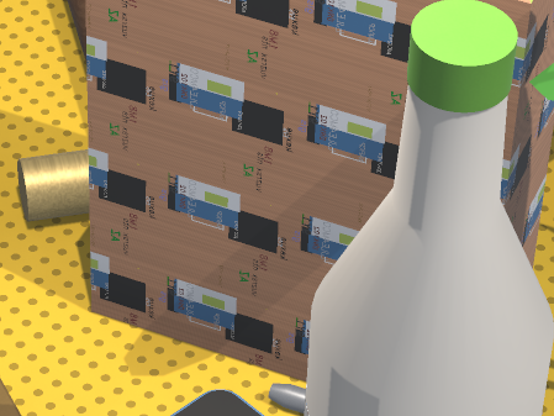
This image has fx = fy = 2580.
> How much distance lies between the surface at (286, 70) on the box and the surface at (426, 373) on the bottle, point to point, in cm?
19.5
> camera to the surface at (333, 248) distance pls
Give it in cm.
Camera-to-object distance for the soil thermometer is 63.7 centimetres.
98.2
